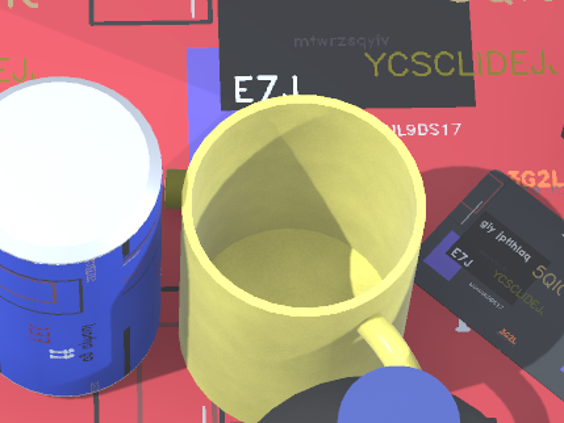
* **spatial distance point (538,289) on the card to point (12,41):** 21.2 cm
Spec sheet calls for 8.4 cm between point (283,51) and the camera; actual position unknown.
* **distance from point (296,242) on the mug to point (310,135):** 7.5 cm
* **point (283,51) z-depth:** 119.5 cm
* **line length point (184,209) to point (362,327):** 6.9 cm
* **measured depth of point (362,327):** 105.6 cm
